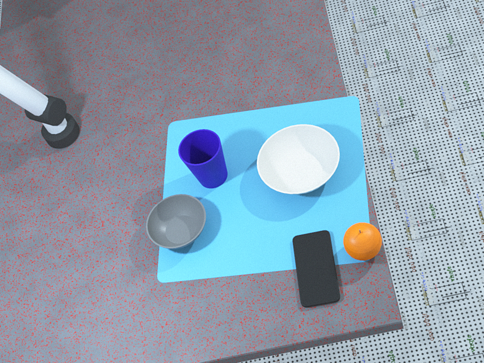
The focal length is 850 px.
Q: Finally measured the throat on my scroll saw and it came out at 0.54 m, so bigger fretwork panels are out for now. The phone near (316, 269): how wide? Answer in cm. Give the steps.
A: Depth ≈ 147.8 cm
Opposite edges: (296, 271), (335, 265)
Span in pixels = √((335 - 296)² + (271 - 265)²) = 39 px
True span = depth × span in pixels / focal length = 147.8 × 39 / 850 = 6.8 cm
